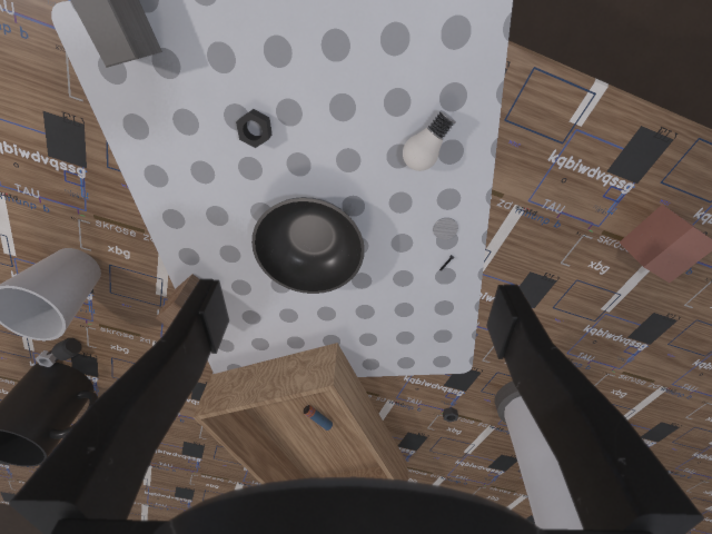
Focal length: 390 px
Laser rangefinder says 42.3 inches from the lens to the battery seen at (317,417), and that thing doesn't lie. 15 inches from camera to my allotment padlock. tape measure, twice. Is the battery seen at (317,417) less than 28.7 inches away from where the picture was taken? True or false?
False.

